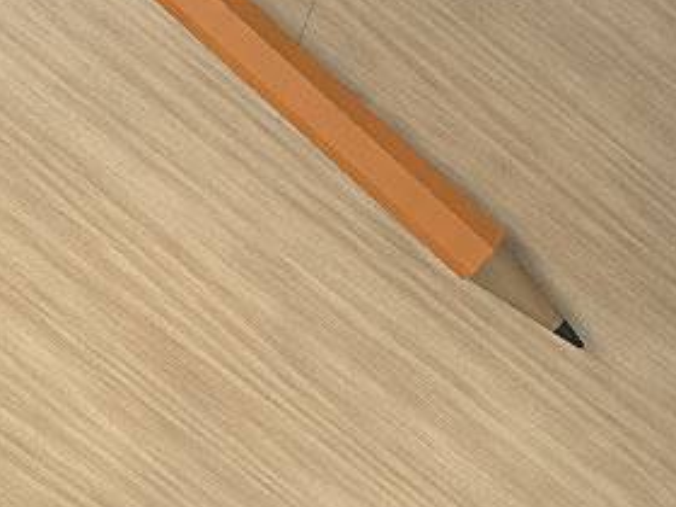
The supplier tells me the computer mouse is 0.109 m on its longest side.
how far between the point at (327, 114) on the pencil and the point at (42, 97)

0.049 m

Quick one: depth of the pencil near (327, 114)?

0.206 m

